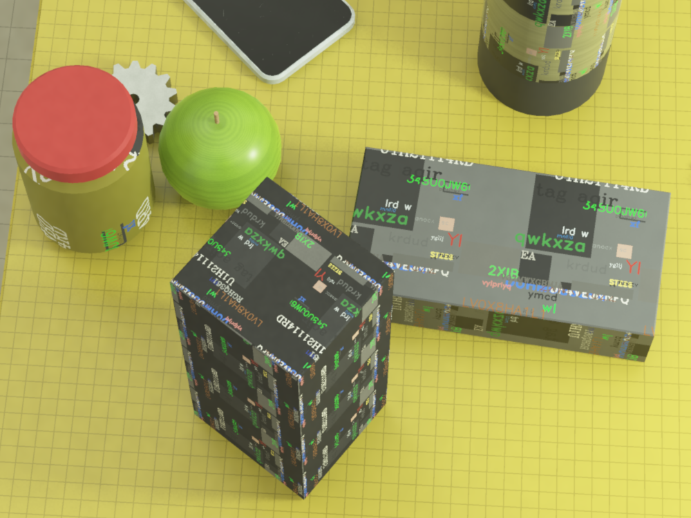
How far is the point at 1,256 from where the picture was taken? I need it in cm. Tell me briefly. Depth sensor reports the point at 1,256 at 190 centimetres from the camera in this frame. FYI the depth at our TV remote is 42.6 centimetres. That's given as 190 centimetres.
